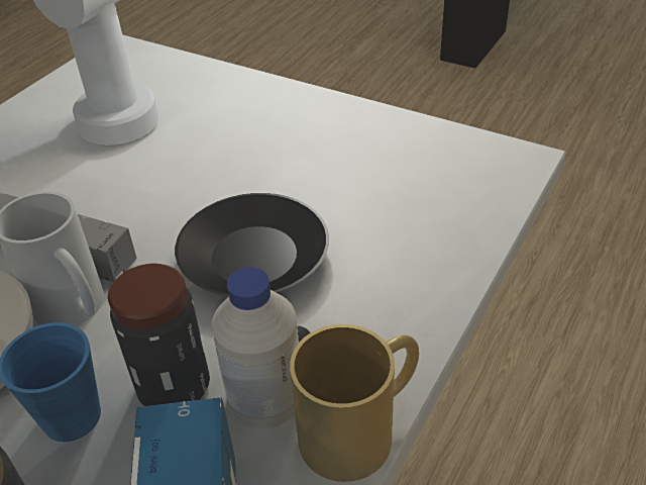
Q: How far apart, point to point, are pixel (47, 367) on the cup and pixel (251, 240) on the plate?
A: Just about 23.8 cm.
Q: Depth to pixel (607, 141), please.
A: Maybe 193.7 cm.
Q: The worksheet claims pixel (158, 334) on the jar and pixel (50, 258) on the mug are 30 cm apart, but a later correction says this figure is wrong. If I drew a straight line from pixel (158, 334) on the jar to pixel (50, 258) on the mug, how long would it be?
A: Approximately 15 cm.
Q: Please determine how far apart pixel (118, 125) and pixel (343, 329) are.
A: Close to 46.1 cm.
